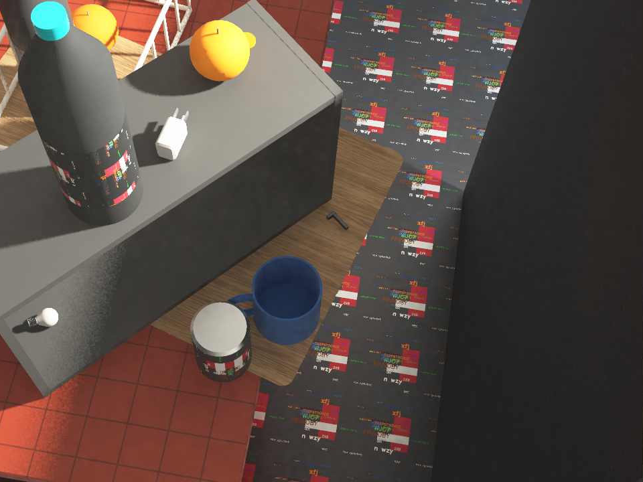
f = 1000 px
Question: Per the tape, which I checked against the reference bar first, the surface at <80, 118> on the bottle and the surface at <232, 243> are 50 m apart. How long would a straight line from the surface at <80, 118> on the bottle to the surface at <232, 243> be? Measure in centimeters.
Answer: I think there's been a mix-up: it looks like 50 centimetres, not 50 m.

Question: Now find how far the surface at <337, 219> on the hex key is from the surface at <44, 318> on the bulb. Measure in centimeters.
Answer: 42.5 centimetres.

